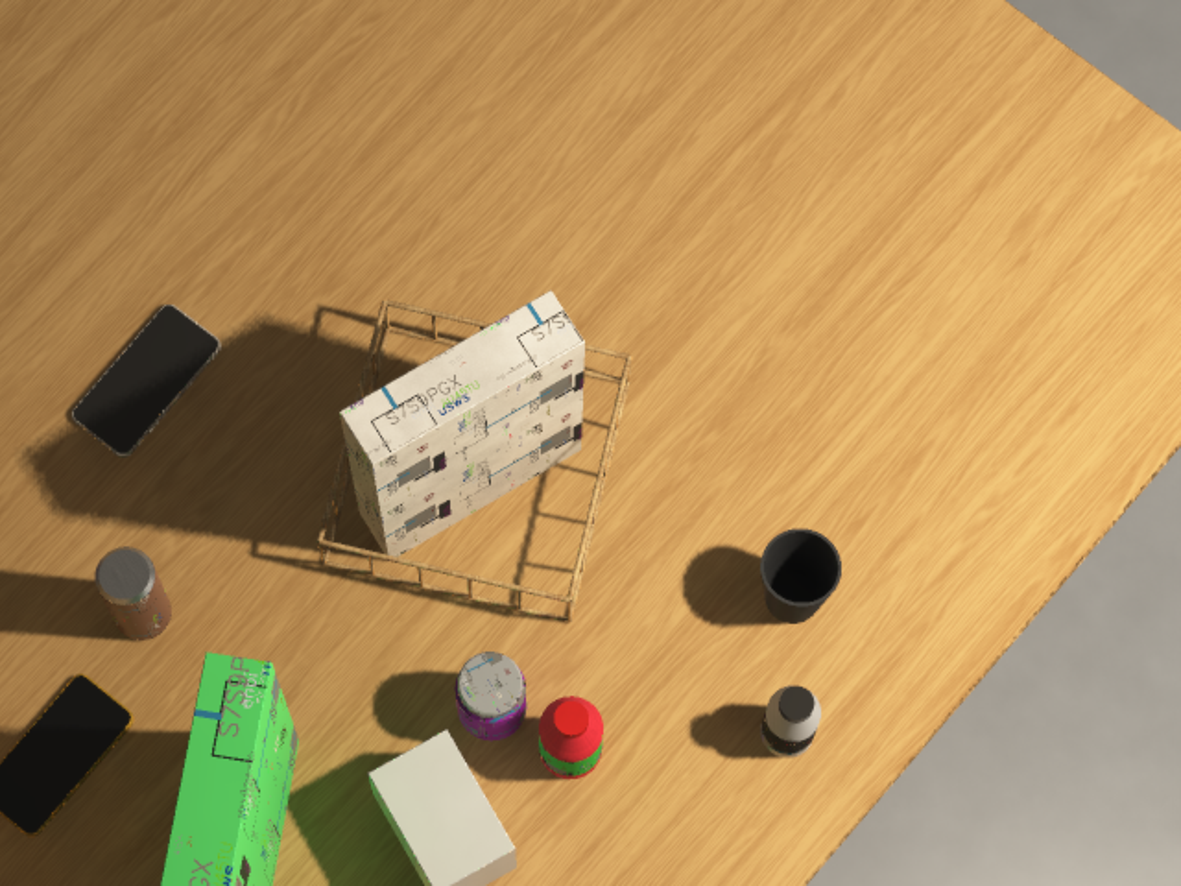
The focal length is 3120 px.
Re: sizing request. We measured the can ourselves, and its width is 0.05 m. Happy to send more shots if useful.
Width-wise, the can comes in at 0.05 m.
